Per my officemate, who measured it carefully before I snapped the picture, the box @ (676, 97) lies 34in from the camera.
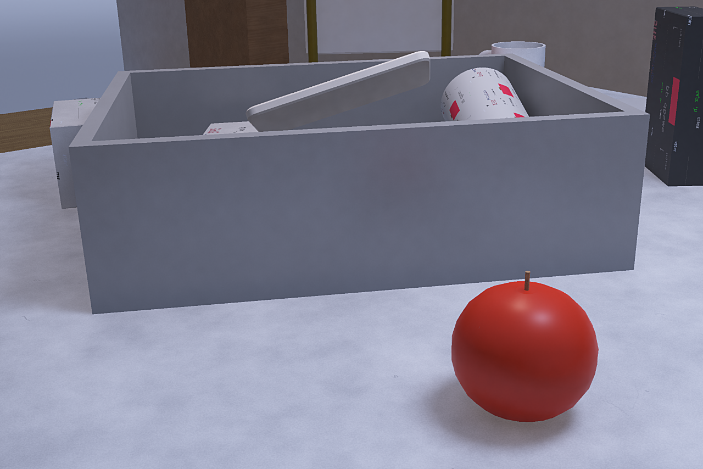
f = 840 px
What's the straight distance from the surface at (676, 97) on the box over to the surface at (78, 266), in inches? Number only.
23.9
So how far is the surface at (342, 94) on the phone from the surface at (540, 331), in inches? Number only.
12.9
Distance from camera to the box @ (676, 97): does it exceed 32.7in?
yes
